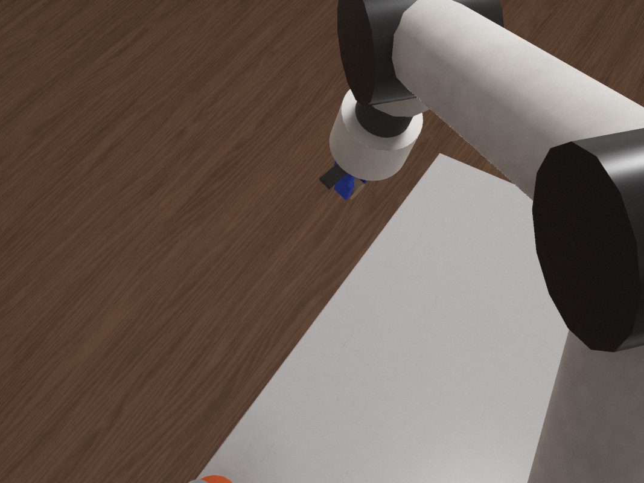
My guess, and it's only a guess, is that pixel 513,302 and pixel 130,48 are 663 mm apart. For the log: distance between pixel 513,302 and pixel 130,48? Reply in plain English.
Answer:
About 1794 mm, straight-line.
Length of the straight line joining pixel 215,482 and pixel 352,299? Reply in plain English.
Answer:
Looks like 384 mm.
